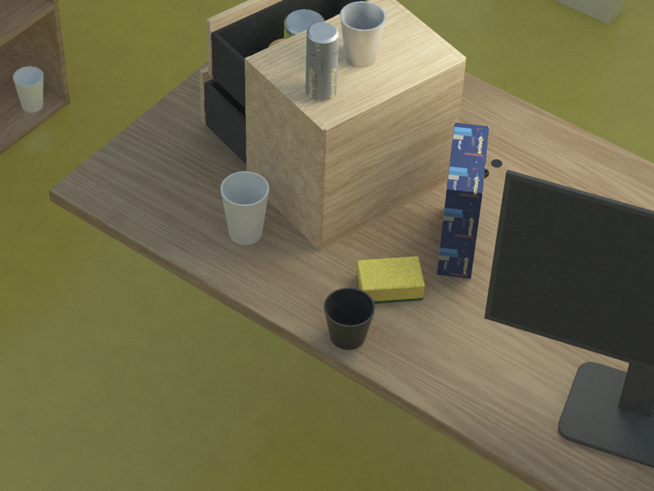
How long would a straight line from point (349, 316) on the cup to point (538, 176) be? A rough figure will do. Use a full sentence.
Between point (349, 316) on the cup and point (538, 176), the distance is 0.5 m.

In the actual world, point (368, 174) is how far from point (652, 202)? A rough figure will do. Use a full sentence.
The vector from point (368, 174) to point (652, 202) has a length of 0.6 m.

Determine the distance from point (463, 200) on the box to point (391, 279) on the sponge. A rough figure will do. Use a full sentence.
The Euclidean distance from point (463, 200) on the box to point (391, 279) on the sponge measures 0.2 m.

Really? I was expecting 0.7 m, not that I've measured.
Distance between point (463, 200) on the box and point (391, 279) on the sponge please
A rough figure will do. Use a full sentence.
The Euclidean distance from point (463, 200) on the box to point (391, 279) on the sponge measures 0.2 m.

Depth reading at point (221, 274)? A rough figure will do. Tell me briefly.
The scene depth at point (221, 274) is 2.8 m.

